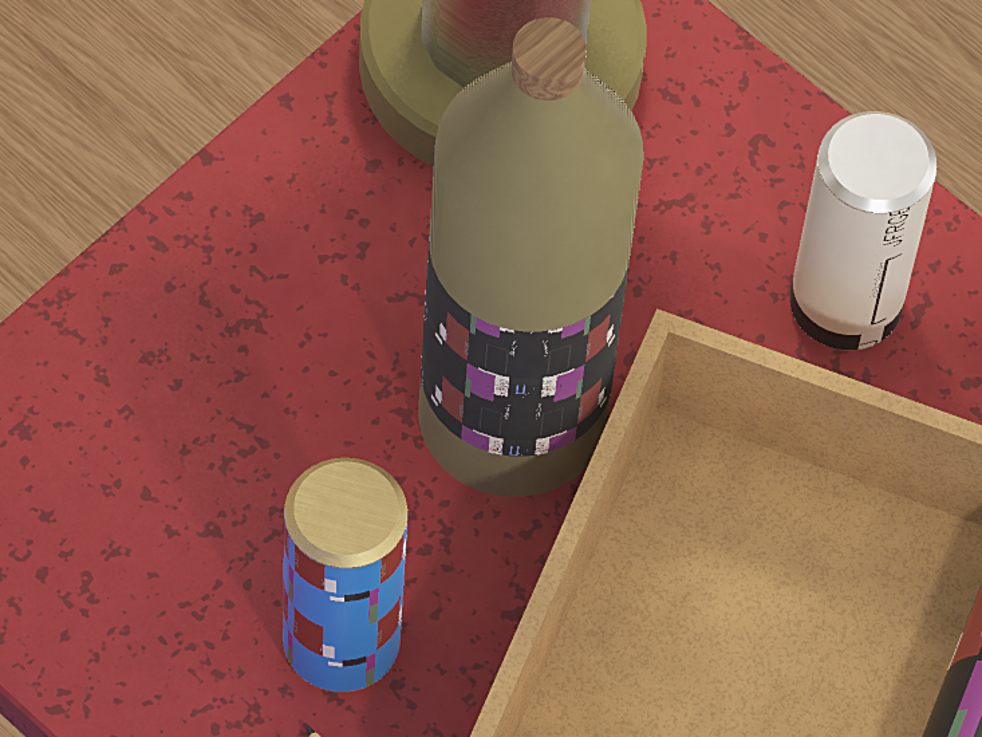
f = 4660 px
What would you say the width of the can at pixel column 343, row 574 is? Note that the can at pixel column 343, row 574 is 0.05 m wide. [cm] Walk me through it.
Real size = 5.0 cm (from the question)
So the width is 5.0 cm.
